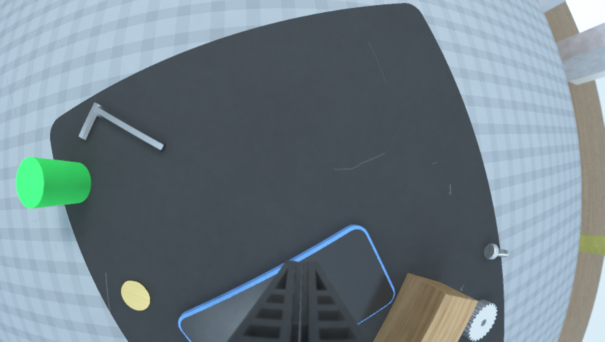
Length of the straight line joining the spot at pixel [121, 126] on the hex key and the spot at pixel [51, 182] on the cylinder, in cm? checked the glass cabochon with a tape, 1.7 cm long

6.3 centimeters

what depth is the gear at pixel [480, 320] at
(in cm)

18.8 centimeters

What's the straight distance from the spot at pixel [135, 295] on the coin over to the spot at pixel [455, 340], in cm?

23.7 centimeters

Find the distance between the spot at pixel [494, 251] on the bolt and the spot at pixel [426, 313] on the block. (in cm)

10.7 centimeters

